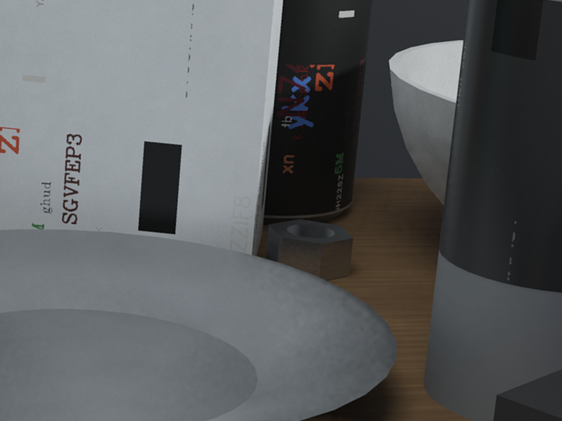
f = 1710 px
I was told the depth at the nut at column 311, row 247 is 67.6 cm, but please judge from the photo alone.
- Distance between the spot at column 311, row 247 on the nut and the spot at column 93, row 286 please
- 8.4 cm
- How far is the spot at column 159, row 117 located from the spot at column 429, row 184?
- 10 cm
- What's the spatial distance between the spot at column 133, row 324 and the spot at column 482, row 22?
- 13.8 cm
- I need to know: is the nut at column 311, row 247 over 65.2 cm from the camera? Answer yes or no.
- no
